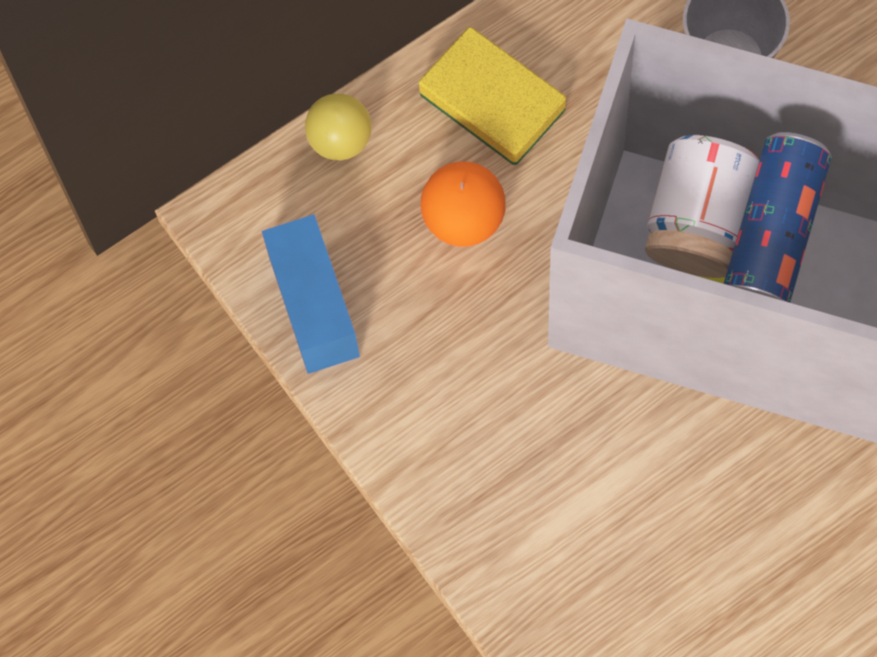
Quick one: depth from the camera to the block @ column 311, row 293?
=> 1.86 m
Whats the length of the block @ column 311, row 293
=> 0.12 m
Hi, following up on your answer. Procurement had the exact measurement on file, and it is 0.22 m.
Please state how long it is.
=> 0.22 m
